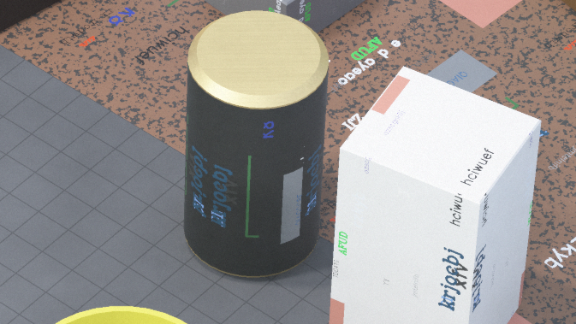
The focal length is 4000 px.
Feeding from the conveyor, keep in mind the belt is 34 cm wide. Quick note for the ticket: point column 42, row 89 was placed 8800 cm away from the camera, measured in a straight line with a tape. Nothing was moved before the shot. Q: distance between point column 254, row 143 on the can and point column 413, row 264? 9 cm
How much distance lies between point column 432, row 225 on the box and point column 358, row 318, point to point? 9 cm
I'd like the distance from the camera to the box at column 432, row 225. 182 cm
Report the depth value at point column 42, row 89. About 202 cm, going by the photo. Is 8800 cm a typo?
